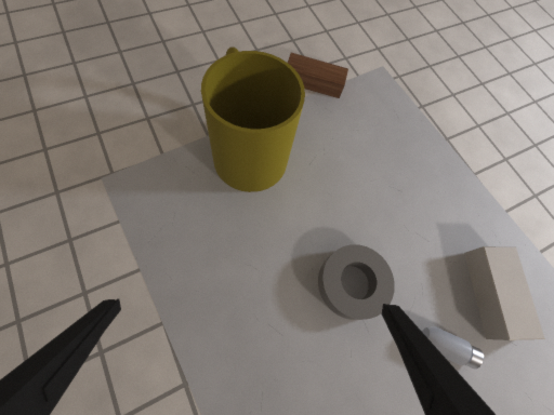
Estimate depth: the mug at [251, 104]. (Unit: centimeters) I'd estimate 29.1 cm.
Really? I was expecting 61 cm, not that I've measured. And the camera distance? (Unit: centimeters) I'd estimate 29.1 cm.
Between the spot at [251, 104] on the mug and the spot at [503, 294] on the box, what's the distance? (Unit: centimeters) That's roughly 28.3 cm.
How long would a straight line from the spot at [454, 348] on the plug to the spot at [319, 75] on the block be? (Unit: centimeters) My estimate is 29.7 cm.
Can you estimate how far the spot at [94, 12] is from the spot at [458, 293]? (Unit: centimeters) The distance is about 51.3 cm.
